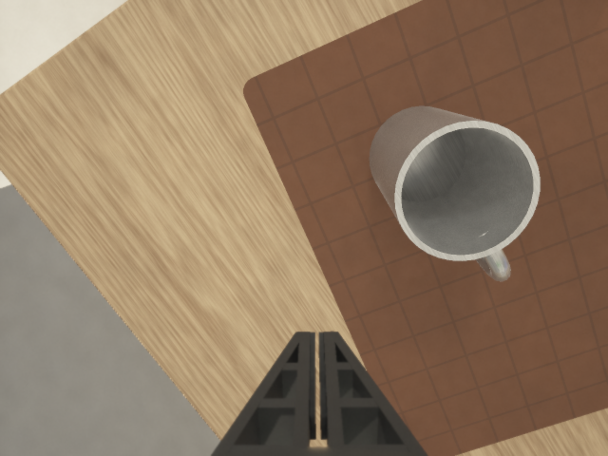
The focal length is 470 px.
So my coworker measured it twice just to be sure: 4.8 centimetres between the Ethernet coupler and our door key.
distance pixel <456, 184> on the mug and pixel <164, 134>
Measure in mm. 195 mm.
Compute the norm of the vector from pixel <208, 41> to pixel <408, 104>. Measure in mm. 133 mm.
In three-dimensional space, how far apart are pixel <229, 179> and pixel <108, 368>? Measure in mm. 515 mm.
